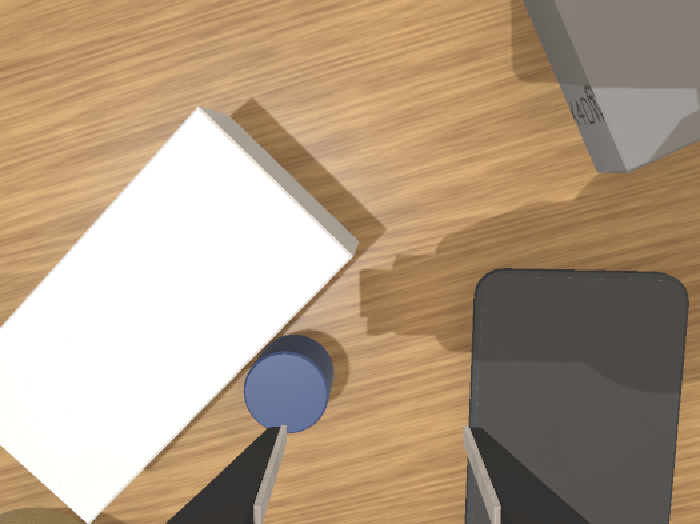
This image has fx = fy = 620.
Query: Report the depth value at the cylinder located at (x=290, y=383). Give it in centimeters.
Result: 21.1 centimeters
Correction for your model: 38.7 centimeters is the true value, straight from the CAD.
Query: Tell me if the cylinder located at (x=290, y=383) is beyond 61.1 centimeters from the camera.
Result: No
